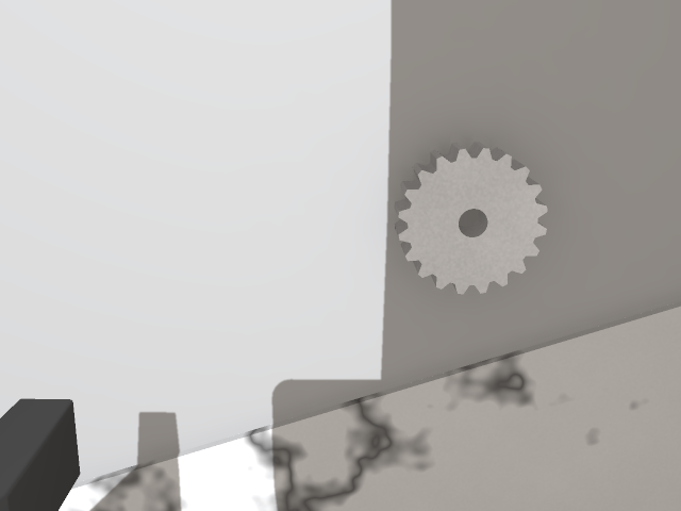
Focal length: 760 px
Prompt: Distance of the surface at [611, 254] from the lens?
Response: 180 mm

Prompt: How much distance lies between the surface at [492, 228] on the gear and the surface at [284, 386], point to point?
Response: 64 mm

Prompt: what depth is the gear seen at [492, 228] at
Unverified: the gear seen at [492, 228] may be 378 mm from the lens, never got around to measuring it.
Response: 167 mm

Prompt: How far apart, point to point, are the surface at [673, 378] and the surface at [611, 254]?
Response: 36 mm

